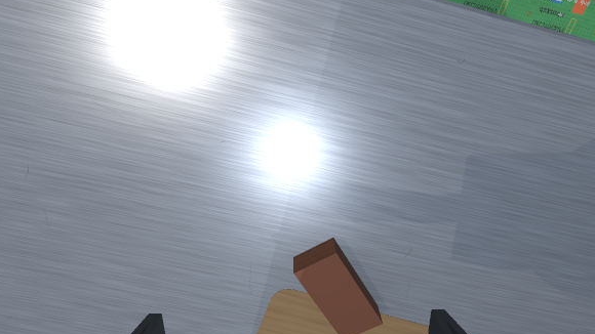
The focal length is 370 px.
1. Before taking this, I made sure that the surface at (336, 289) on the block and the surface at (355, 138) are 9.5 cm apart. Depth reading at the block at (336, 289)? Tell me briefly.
Depth: 23.1 cm.
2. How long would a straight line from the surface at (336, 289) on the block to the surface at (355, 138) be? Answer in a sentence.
No need to estimate: it's 9.5 cm.
